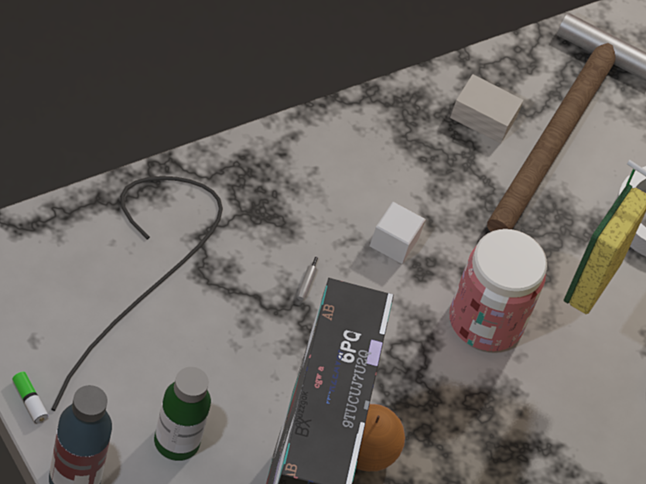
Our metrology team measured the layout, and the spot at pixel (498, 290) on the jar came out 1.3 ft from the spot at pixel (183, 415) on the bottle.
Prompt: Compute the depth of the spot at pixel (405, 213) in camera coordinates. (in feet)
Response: The depth is 11 ft.

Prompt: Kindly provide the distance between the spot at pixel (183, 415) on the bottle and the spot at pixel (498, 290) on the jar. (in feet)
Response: It comes to 1.3 ft.

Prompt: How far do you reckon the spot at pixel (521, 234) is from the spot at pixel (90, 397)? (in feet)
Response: It comes to 1.9 ft.

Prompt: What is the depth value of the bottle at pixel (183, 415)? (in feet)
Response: The depth is 10.2 ft.

